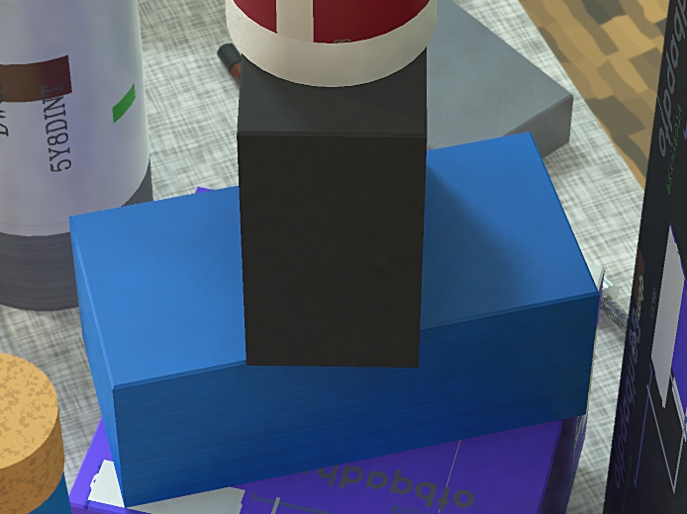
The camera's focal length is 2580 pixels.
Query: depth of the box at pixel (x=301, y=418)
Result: About 29 inches.
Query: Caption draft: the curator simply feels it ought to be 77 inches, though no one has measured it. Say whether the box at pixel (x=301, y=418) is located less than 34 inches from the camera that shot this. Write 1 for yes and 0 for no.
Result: 1
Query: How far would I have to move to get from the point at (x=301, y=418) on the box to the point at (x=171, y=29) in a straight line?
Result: About 13 inches.
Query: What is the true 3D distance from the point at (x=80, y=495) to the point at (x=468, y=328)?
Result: About 5 inches.
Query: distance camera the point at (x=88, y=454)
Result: About 30 inches.
